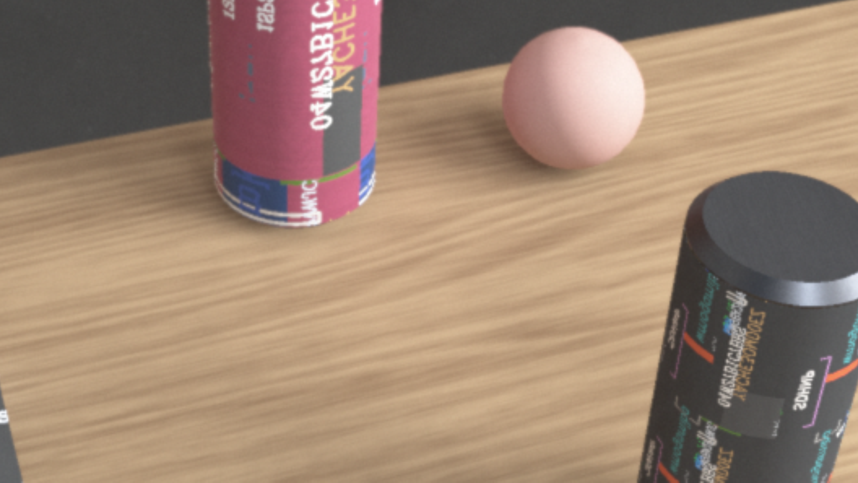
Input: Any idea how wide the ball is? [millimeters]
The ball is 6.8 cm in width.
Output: I'll go with the given 68 mm.
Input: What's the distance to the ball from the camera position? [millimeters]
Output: The camera is 755 mm from the ball.
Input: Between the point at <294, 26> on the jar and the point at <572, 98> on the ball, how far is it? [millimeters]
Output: 150 mm
